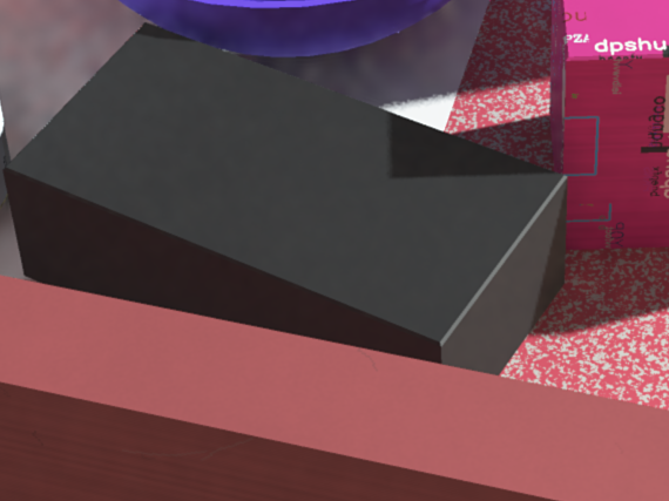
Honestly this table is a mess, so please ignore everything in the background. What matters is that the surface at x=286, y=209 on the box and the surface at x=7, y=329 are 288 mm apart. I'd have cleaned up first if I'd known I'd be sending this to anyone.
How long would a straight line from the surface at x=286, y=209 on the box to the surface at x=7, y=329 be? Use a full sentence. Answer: The surface at x=286, y=209 on the box and the surface at x=7, y=329 are 288 mm apart.
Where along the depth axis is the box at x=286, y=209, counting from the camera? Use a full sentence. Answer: Seen from the camera, the box at x=286, y=209 lies at a depth of 593 mm.
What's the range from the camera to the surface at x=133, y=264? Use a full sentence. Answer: The depth at the surface at x=133, y=264 is 605 mm.
